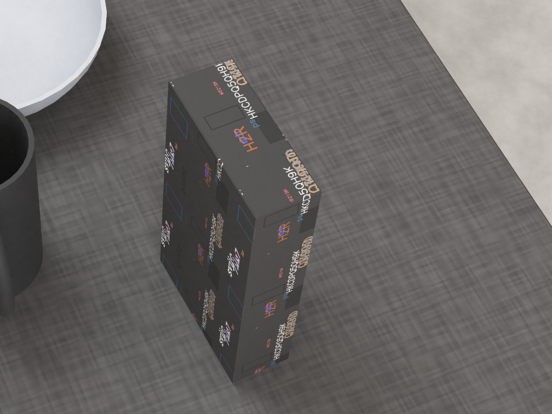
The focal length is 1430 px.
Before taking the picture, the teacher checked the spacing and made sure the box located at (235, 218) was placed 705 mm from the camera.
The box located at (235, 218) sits 705 mm from the camera.
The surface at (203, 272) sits 787 mm from the camera.
